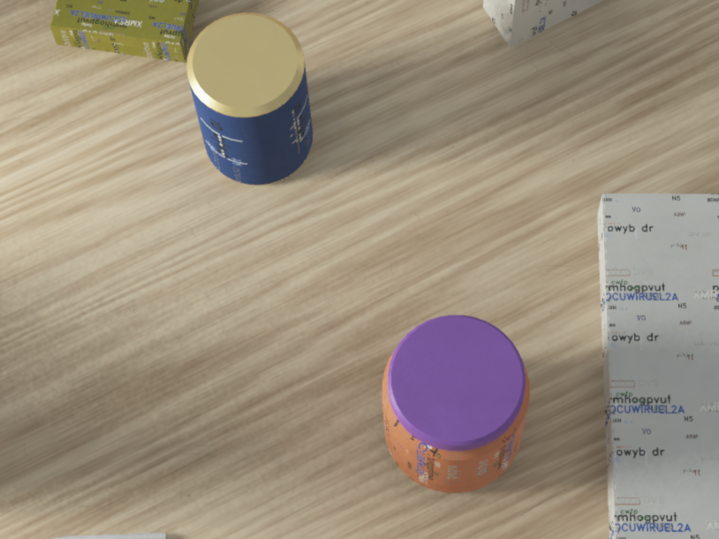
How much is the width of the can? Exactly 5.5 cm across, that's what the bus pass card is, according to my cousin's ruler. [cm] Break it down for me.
Depth: about 113.5 cm
Opposite edges: (195, 106), (308, 92)
Span in pixels = sqrt((308 - 195)^2 + (106 - 92)^2) = 114 px
Focal length: about 1800 px
Physical span = depth * span in pixels / focal length = 113.5 * 114 / 1800 = 7.2 cm
